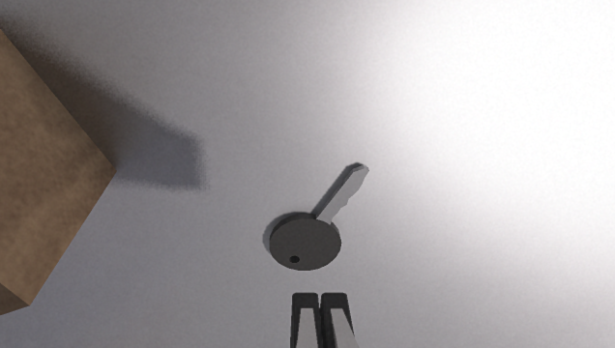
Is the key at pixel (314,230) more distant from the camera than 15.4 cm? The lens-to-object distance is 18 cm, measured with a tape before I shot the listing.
yes
